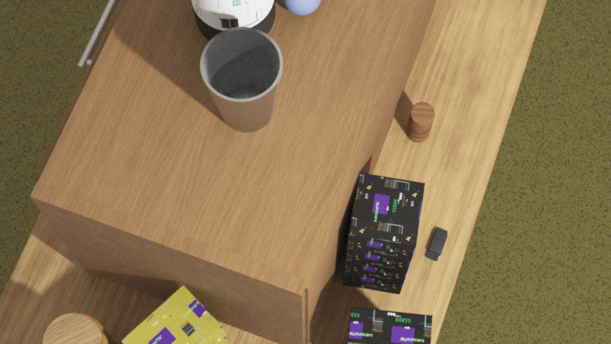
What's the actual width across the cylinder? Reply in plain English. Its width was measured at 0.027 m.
0.027 m

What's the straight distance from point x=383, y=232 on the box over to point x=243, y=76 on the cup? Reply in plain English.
I get 0.204 m.

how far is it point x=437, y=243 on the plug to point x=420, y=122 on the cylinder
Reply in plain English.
Straight line: 0.142 m.

